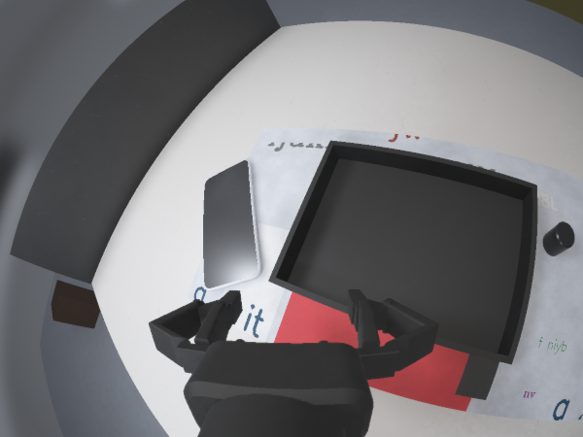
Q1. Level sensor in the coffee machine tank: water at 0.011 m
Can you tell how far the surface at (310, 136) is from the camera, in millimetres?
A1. 288 mm.

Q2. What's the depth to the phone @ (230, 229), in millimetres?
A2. 267 mm.

